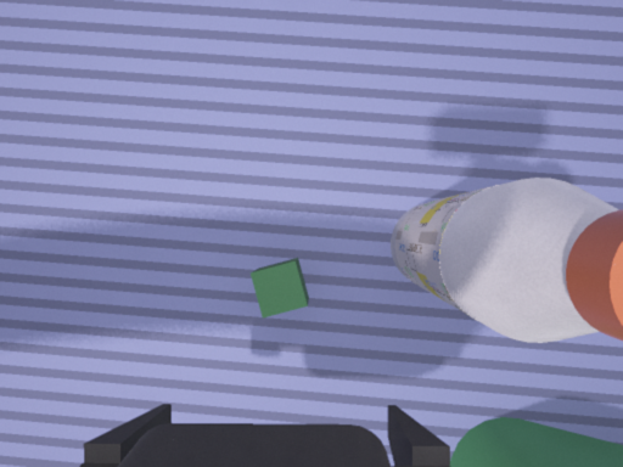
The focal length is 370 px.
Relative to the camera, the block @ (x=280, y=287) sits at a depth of 21.2 cm.
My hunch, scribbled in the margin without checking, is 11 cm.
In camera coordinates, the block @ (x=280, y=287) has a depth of 21.2 cm.
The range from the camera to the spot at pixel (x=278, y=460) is 9.5 cm.
